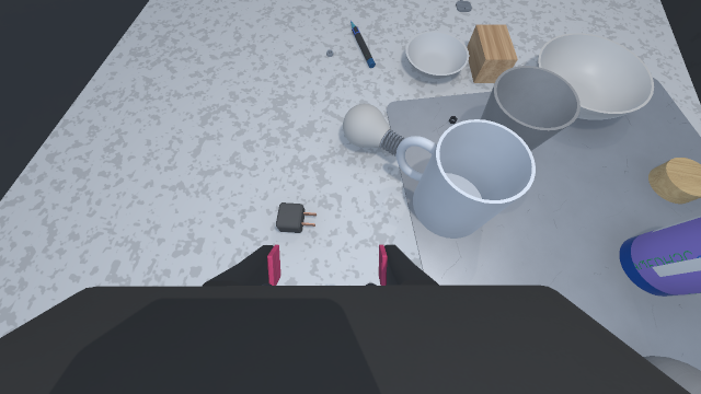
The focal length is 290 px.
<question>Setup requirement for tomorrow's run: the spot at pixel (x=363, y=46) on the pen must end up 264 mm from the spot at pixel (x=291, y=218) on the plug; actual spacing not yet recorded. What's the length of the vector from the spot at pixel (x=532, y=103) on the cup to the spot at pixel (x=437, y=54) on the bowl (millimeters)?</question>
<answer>178 mm</answer>
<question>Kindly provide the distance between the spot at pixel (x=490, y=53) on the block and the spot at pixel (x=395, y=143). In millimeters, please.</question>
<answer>203 mm</answer>
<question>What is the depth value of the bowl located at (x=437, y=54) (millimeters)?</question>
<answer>455 mm</answer>
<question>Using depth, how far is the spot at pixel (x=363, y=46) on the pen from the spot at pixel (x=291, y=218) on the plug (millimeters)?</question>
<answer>301 mm</answer>
